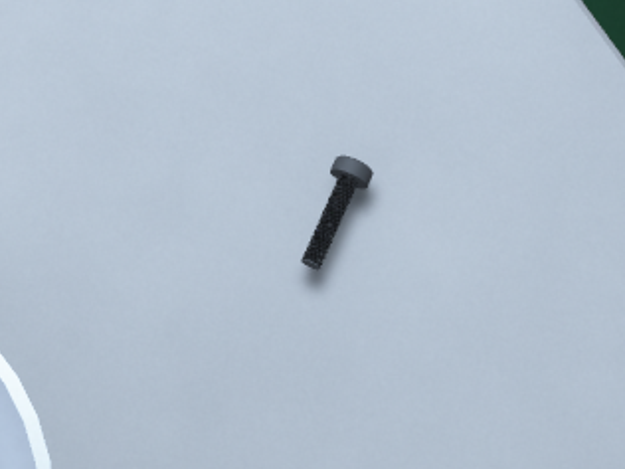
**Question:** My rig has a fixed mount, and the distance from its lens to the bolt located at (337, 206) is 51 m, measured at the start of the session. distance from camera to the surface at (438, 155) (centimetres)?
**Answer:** approx. 52 centimetres

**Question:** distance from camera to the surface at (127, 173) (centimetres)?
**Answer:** approx. 52 centimetres

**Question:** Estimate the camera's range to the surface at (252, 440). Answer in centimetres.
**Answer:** approx. 50 centimetres

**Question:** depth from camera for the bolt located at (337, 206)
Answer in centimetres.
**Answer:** About 51 centimetres, going by the photo. Is 51 m a typo?

